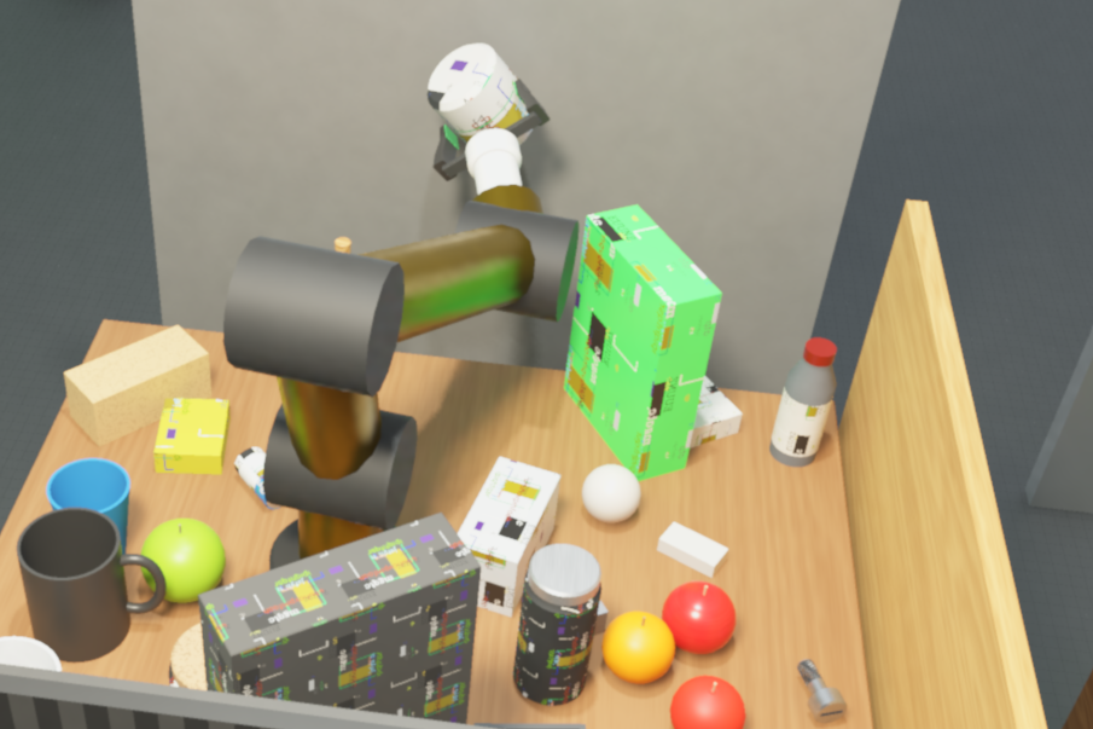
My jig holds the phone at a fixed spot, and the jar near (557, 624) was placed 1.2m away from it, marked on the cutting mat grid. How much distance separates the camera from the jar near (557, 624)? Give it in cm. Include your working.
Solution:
Depth ≈ 120.0 cm, as given
So the depth is 120.0 cm.
